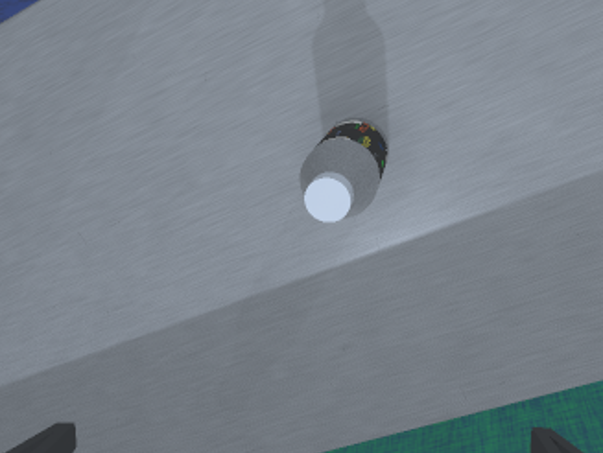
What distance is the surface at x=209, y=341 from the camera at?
58.2 centimetres.
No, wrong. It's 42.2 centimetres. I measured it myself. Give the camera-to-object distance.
42.2 centimetres.
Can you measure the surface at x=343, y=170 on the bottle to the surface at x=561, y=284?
17.8 centimetres.
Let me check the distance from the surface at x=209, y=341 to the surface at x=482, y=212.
22.1 centimetres.
